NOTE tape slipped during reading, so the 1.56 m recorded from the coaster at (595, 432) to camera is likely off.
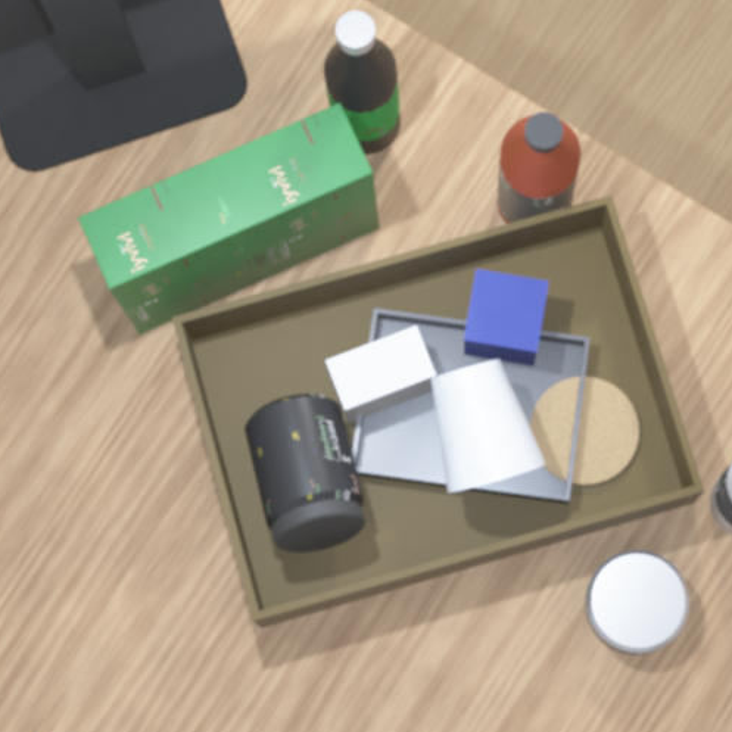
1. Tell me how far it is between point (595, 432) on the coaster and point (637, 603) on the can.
~0.15 m
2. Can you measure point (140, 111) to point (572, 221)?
~0.39 m
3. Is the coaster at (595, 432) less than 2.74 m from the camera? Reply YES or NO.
YES
